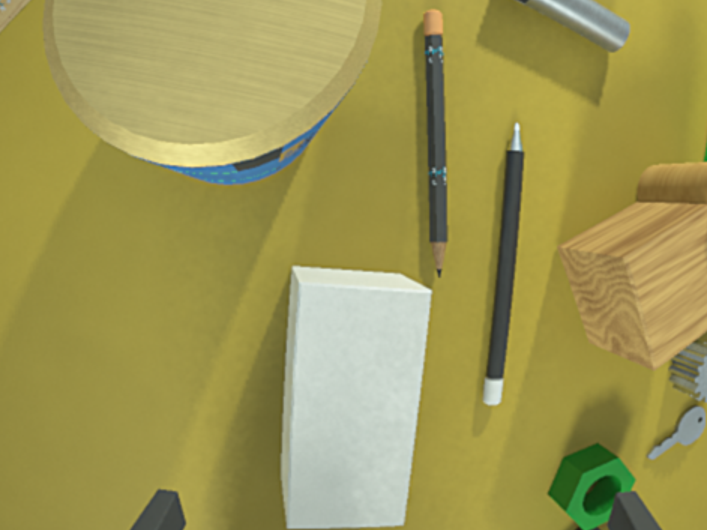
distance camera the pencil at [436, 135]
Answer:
about 21 cm
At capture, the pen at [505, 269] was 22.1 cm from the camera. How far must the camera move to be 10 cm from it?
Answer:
12.1 cm
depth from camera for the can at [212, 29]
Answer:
about 9.6 cm
